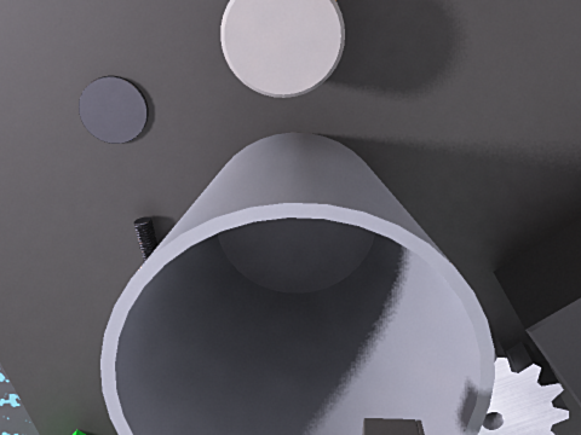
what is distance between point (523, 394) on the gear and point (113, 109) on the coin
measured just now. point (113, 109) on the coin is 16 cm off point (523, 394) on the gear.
16 cm
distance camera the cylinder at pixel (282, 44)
around 17.3 cm
